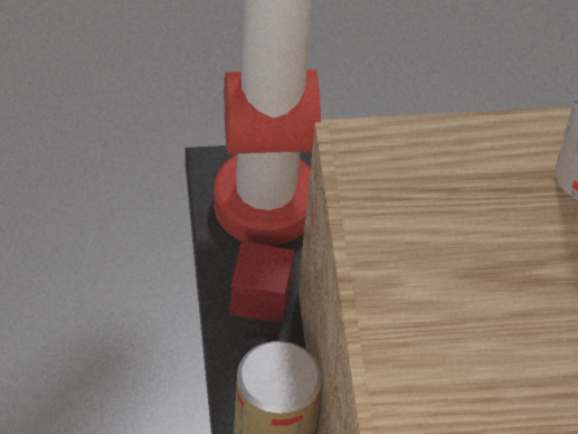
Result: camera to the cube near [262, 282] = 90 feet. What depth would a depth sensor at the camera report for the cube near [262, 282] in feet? Roughly 5.8 feet. The 90 feet figure must have the wrong number or unit.
